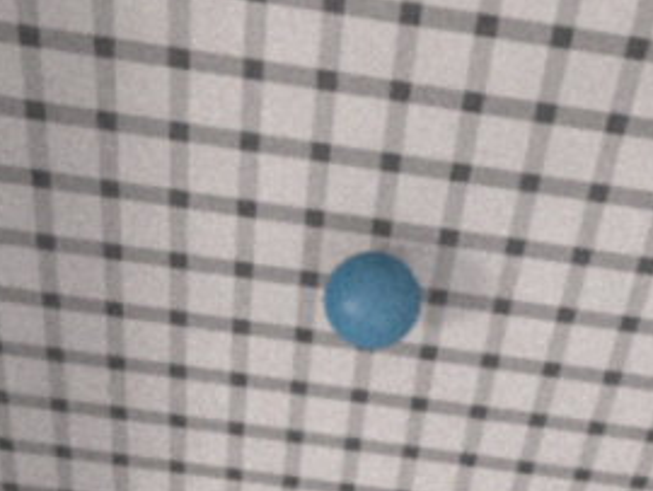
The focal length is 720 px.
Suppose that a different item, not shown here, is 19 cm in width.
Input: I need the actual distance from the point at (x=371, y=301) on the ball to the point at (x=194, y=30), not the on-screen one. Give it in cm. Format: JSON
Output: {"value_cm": 20}
